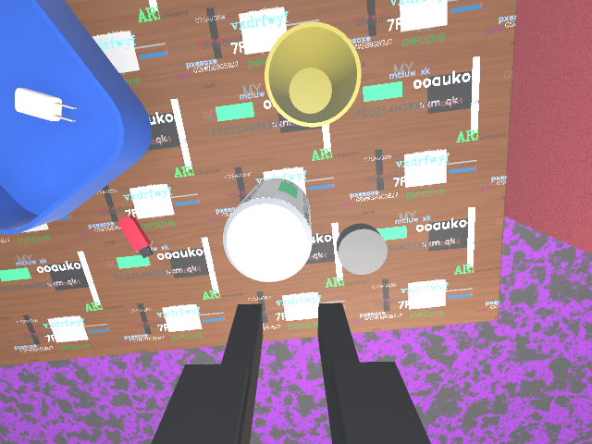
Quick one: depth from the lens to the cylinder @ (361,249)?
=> The cylinder @ (361,249) is at a depth of 13.9 inches.
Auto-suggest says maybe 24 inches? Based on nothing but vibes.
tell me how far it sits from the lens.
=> Measured from the camera, the cylinder @ (361,249) is 13.9 inches away.
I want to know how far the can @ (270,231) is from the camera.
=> The distance between the lens and the can @ (270,231) is 10.1 inches.
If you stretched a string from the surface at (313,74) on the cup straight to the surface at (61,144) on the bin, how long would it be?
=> A straight line from the surface at (313,74) on the cup to the surface at (61,144) on the bin would be 11.1 inches long.
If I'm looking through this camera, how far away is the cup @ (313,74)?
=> The cup @ (313,74) sits 12.6 inches from the camera.
